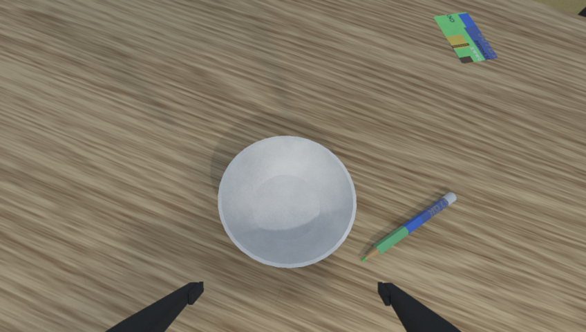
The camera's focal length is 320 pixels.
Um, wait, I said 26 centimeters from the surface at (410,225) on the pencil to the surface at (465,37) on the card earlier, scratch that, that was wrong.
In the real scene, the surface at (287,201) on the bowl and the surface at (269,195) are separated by 1.8 centimeters, point to point.
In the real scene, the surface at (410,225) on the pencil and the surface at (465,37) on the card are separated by 28.7 centimeters, point to point.
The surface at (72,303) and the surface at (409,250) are 29.4 centimeters apart.
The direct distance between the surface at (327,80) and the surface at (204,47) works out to 15.3 centimeters.
